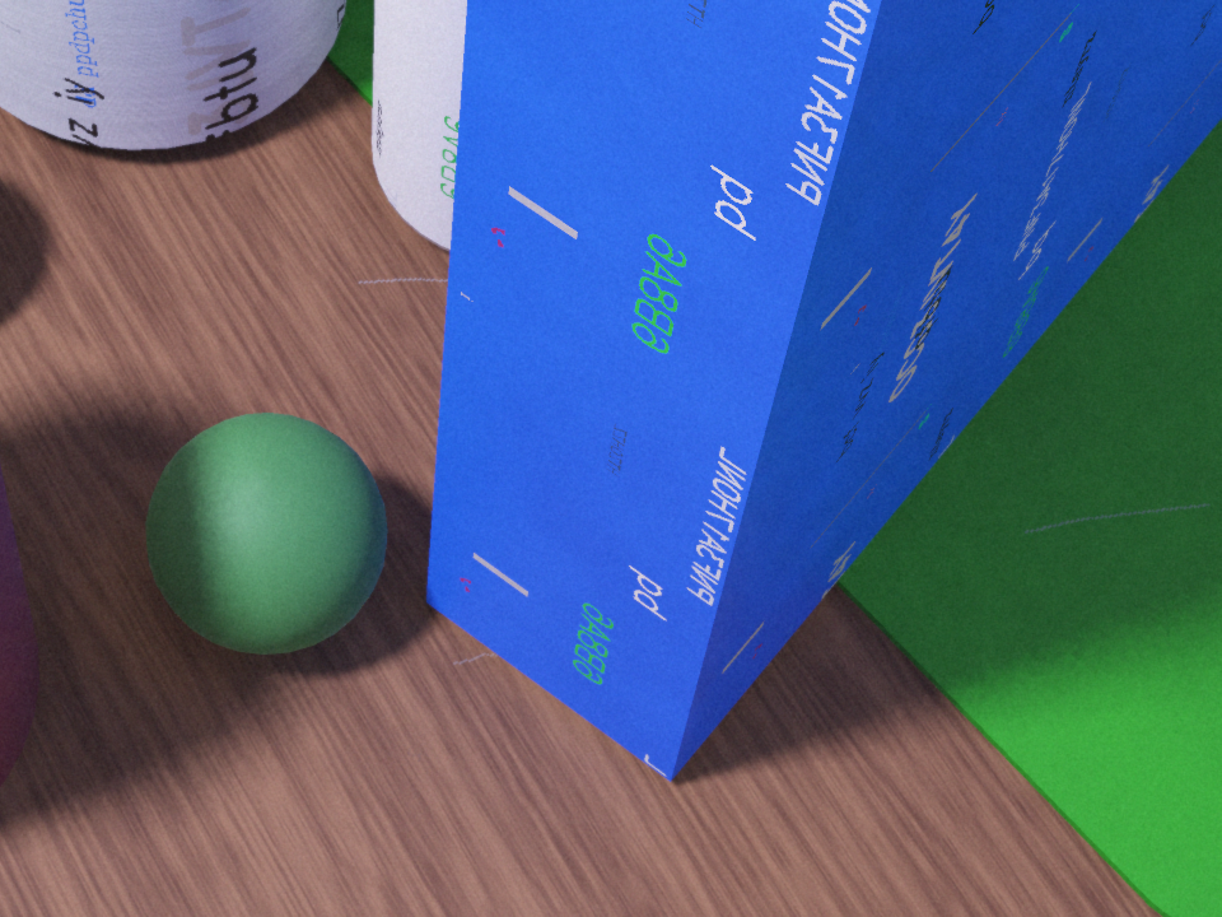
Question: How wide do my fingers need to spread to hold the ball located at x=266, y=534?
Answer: My estimate is 1.6 inches.

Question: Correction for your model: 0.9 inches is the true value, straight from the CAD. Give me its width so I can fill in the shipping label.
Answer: 0.9 inches wide.

